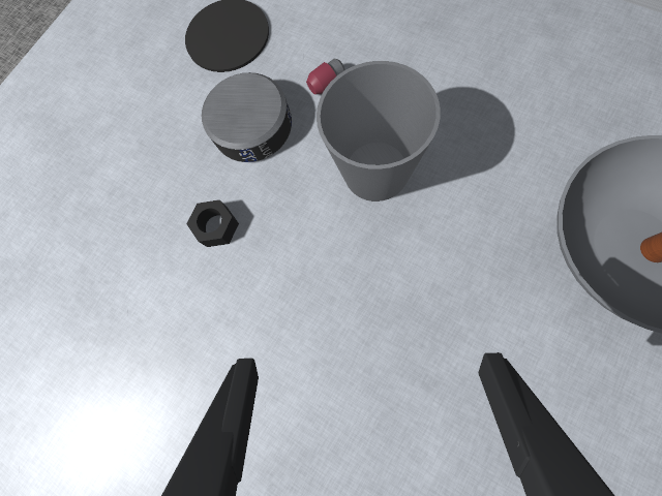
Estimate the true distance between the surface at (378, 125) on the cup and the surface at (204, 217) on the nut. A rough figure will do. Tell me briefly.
Around 19 cm.
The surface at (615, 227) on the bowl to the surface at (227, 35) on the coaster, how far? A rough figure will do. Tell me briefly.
Roughly 44 cm.
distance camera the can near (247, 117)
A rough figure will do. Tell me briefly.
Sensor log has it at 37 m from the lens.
It looks closer to 37 cm, so I'd double-check that 37 m.
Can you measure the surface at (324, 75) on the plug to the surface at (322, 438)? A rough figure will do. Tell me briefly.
Around 34 cm, point to point.
